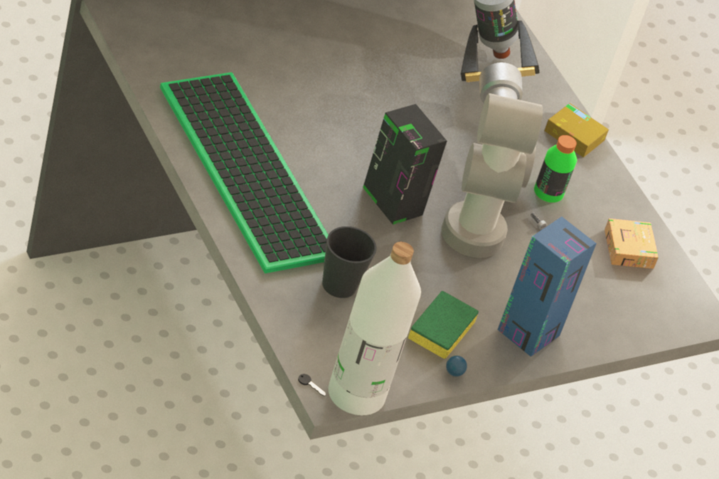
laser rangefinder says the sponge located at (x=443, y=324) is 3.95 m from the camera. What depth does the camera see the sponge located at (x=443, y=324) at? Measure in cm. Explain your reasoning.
Depth = 395.0 cm (given)
So the depth is 395.0 cm.
